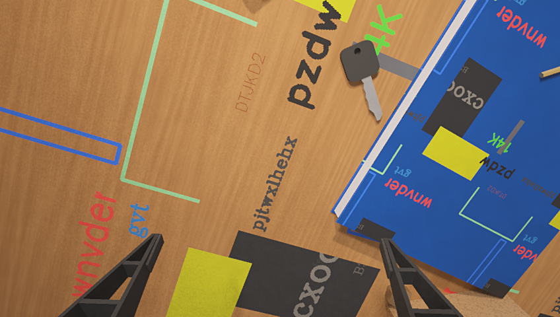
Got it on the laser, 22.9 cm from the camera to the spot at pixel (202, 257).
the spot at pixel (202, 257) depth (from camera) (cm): 22.9
